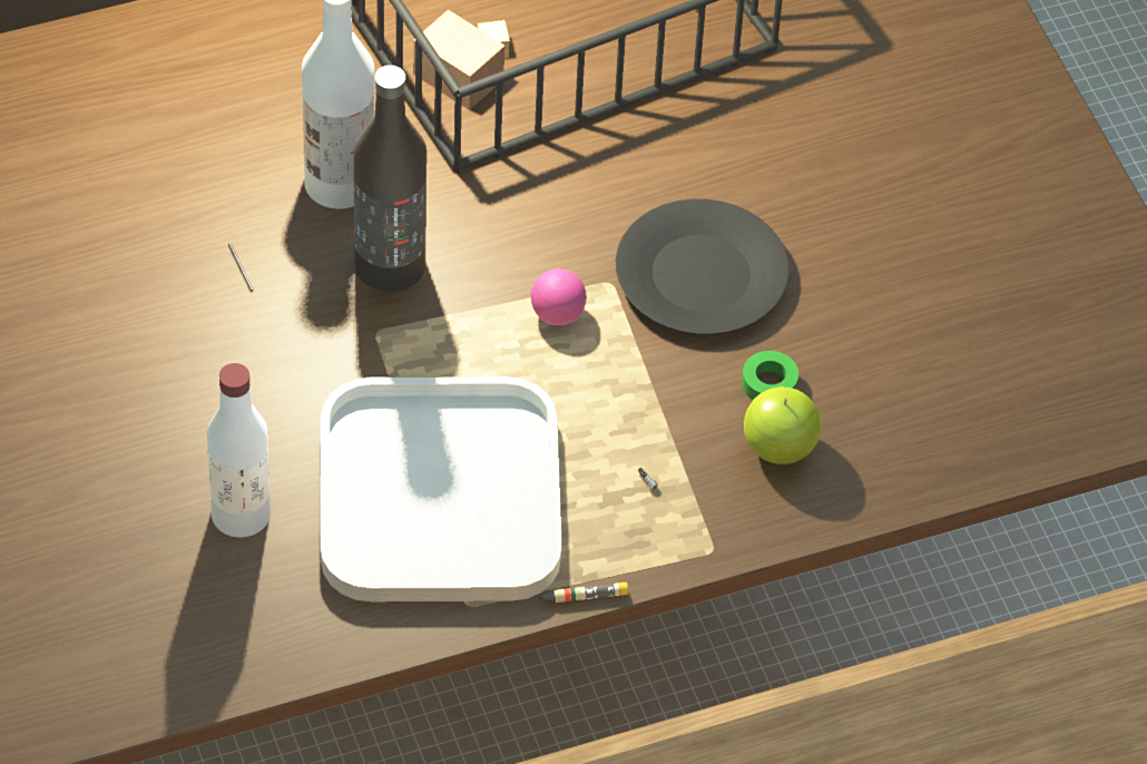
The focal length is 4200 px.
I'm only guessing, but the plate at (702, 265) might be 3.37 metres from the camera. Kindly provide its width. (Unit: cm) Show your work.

Depth ~ 447.1 cm
Endpoints: (616, 265), (787, 265)
Size in pixels = 787 - 616 = 171 px
Physical size = depth * size in pixels / focal length = 447.1 * 171 / 4200 = 18.2 cm
